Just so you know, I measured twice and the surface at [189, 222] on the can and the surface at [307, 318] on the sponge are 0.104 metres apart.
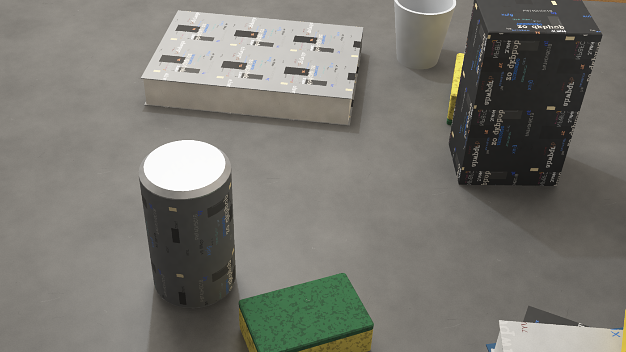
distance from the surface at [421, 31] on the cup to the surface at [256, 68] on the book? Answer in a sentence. It comes to 0.175 metres.
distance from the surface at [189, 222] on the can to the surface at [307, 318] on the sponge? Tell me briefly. According to the information above, 0.104 metres.
